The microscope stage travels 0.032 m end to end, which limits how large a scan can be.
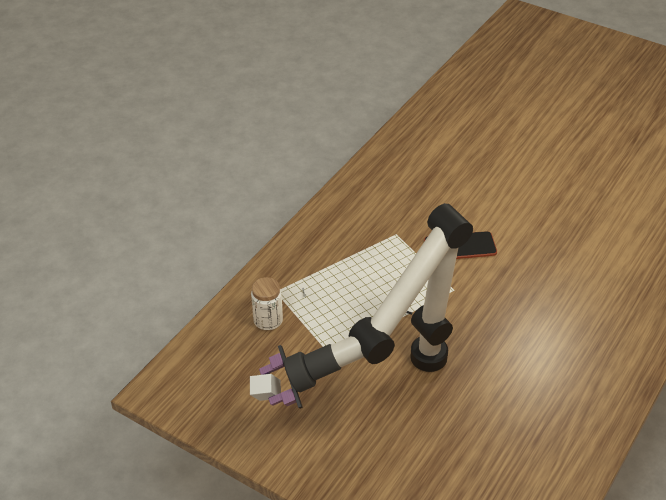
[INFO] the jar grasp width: 0.06 m
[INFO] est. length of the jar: 0.11 m
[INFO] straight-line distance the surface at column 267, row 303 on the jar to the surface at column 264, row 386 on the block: 0.31 m
